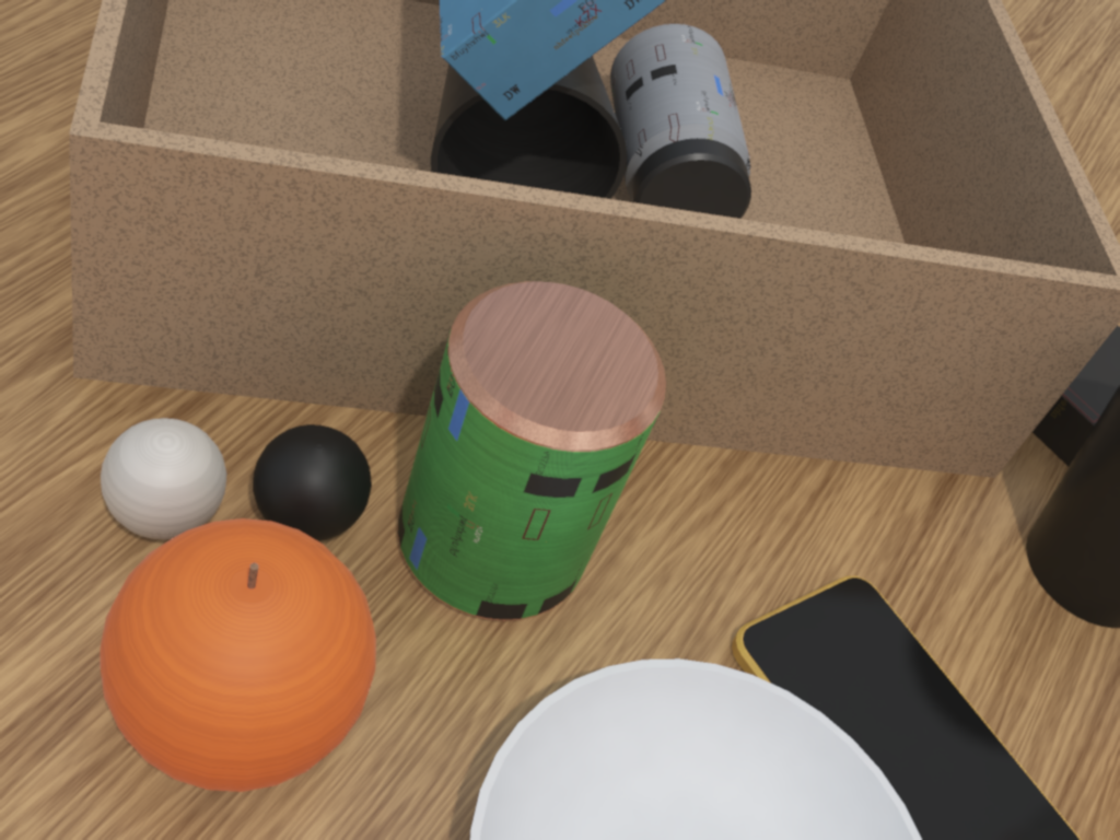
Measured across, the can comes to 2.8in.
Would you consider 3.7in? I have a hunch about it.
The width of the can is 2.8in.
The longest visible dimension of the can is 4.9in.
